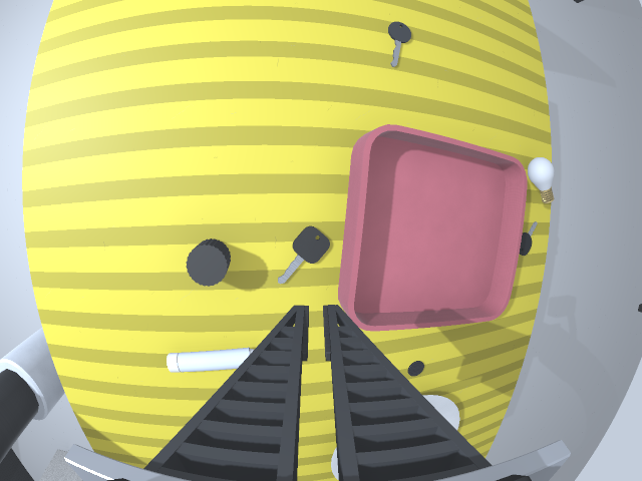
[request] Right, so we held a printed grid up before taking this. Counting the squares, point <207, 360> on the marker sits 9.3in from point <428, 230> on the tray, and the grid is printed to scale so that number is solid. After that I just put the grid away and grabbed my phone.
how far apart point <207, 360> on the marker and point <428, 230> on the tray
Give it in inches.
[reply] 9.3in.
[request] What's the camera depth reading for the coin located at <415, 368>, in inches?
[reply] Approximately 11.8in.
